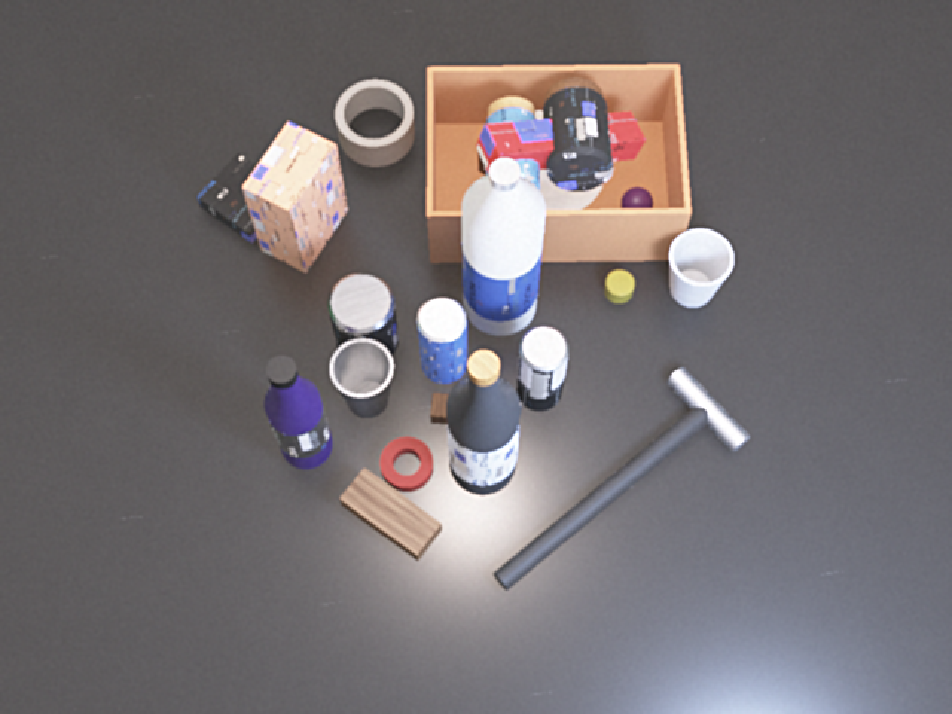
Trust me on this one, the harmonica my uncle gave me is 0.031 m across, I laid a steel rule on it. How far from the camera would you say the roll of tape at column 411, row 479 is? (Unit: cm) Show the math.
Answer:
Physical size ≈ 5.9 cm
Edges: (381, 464), (433, 464)
Size in the image = 433 − 381 = 52 px
Focal length ≈ 1410 px
Distance = focal length × physical size / size in the image = 1410 × 5.9 / 52 = 160.0 cm
